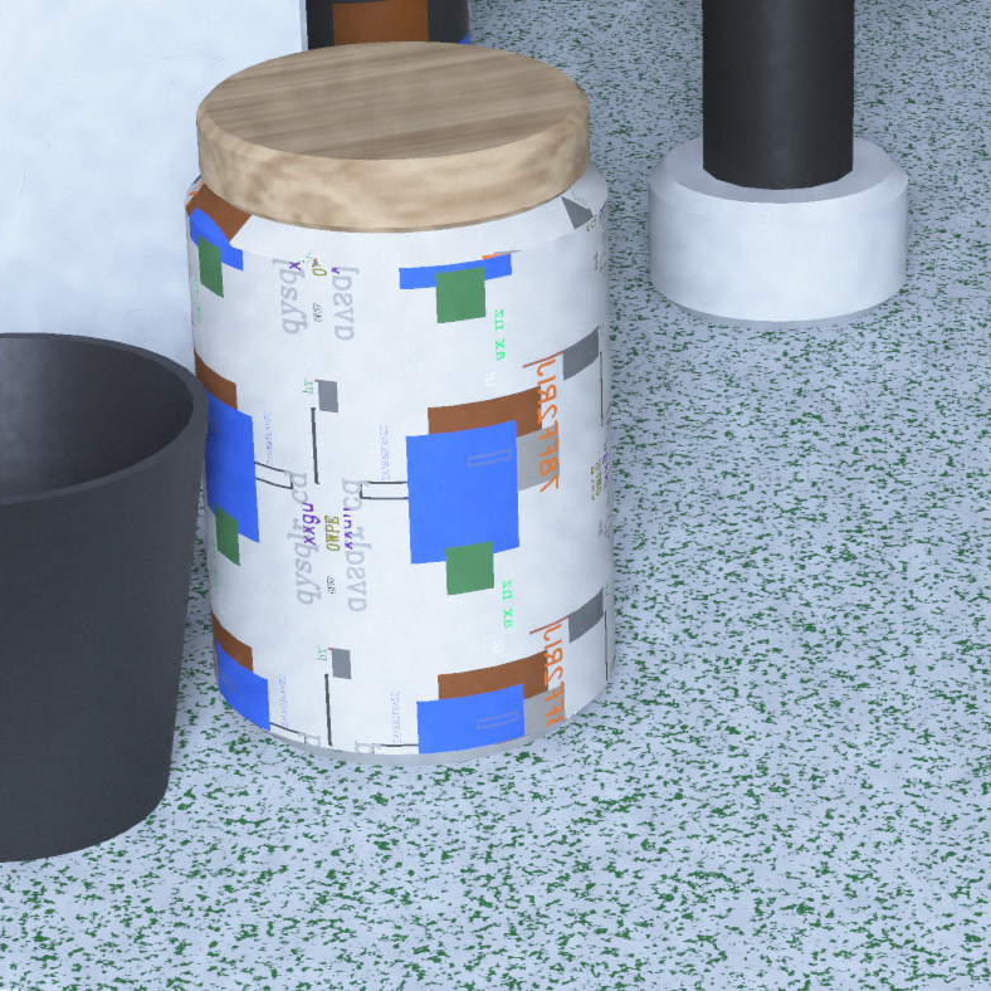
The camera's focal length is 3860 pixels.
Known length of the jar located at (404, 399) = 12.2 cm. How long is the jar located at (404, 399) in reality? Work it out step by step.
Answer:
Physical size = 12.2 cm (from the question)
So the length is 12.2 cm.
